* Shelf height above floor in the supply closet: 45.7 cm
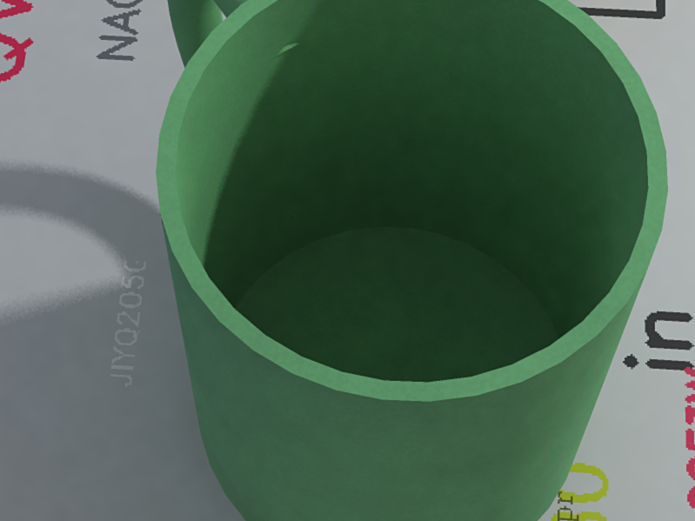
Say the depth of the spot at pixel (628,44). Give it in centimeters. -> 40.6 cm
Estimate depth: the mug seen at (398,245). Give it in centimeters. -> 38 cm
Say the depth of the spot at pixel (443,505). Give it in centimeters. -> 31 cm
